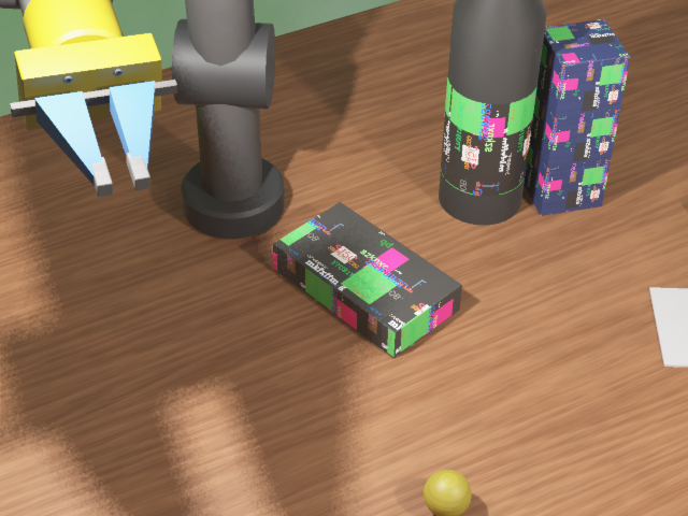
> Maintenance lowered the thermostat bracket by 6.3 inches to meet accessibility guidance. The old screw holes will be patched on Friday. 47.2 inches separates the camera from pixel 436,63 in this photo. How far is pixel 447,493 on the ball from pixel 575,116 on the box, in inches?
Roughly 12.7 inches.
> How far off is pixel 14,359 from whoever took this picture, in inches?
Roughly 36.5 inches.
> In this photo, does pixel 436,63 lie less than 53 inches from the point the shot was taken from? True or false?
True.
